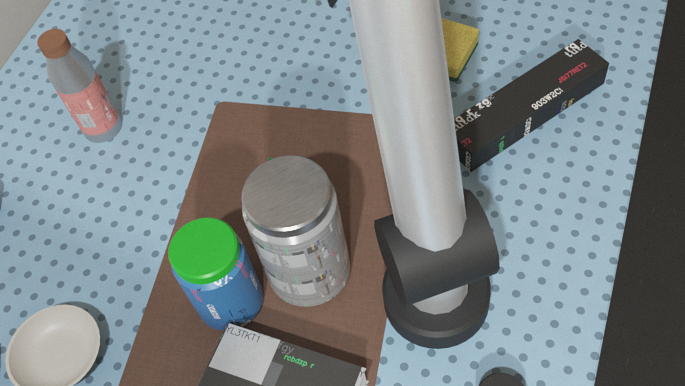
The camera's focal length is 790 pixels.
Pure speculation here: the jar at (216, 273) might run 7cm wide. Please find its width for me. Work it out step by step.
Depth: about 70.4 cm
Edges: (182, 288), (249, 259)
Size in pixels = sqrt((249 - 182)^2 + (288 - 259)^2) = 73 px
Physical size = depth * size in pixels / focal length = 70.4 * 73 / 790 = 6.5 cm
